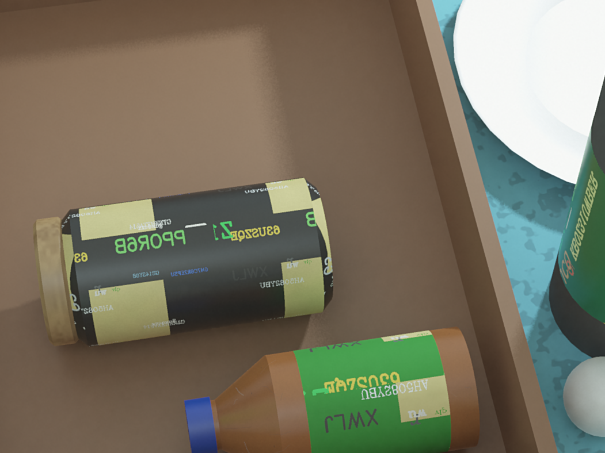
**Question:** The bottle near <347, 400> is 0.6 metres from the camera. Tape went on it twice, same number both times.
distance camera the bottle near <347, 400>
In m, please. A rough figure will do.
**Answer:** 0.6 metres

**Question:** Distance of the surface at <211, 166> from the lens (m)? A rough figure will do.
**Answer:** 0.71 metres

